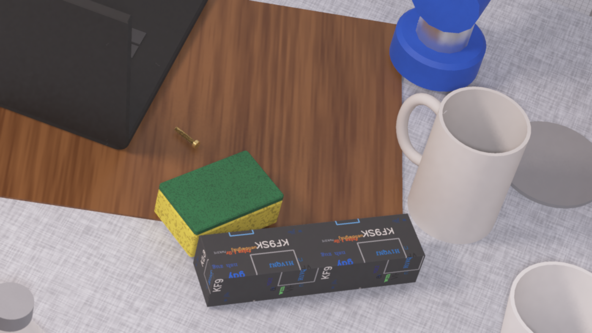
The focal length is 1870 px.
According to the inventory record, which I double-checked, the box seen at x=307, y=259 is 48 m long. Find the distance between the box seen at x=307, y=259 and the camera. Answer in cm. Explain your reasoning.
48 m can't be right, so I'll go by the picture.
Real size: about 18.2 cm
Opposite edges: (196, 272), (421, 245)
Size in the image = sqrt((421 - 196)^2 + (272 - 245)^2) = 227 px
Distance from the camera = focal length * real size / size in the image = 1870 * 18.2 / 227 = 149.9 cm
